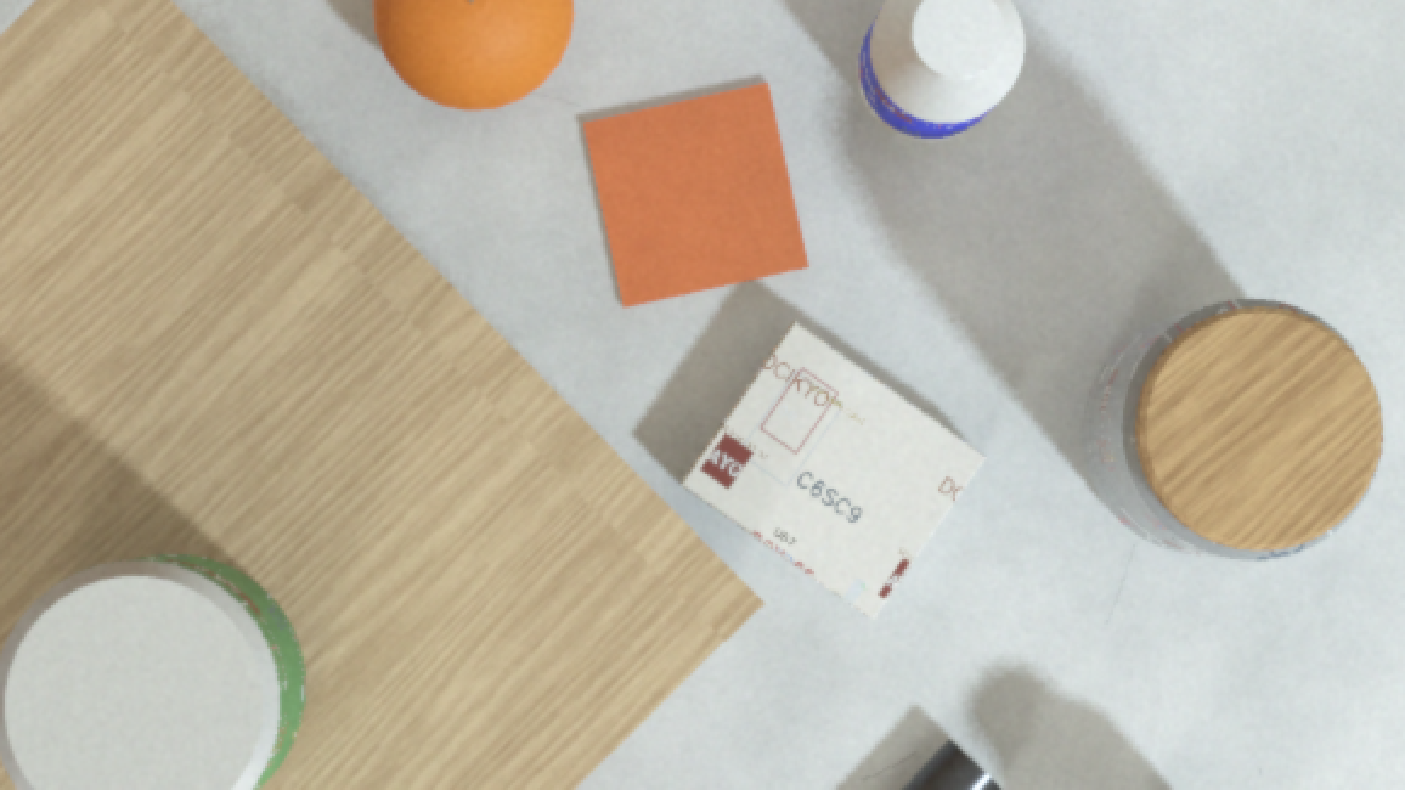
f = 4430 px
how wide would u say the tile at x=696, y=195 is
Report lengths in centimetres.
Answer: about 7 cm
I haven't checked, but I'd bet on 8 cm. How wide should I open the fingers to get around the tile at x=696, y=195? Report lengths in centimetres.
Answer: about 7 cm
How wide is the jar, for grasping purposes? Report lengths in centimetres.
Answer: about 8 cm
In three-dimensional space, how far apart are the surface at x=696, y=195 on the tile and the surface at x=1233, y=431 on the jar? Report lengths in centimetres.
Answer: about 24 cm
